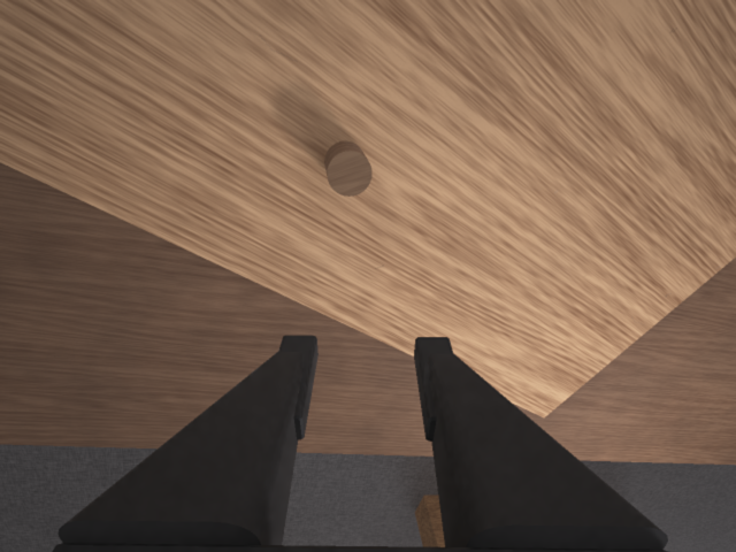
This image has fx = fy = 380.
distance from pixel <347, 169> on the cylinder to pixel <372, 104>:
4.2 centimeters
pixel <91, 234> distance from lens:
22.2 centimeters
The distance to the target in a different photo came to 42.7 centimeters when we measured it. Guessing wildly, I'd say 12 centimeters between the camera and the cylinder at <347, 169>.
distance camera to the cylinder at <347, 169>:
19.8 centimeters
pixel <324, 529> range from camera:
204.6 centimeters
